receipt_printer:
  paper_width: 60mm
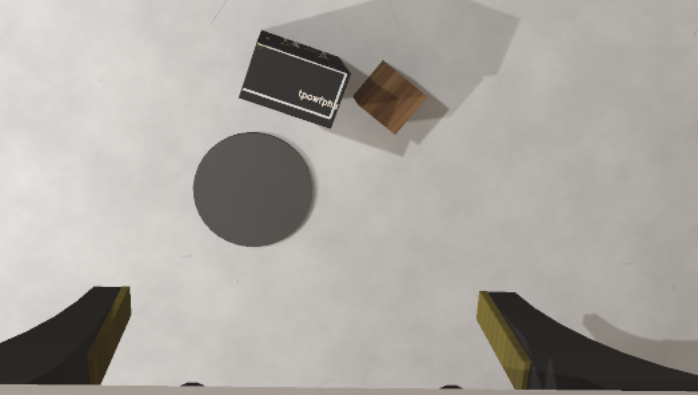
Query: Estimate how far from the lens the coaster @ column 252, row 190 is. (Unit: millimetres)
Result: 519mm
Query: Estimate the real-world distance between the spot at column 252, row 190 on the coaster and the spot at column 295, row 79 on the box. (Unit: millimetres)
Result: 138mm
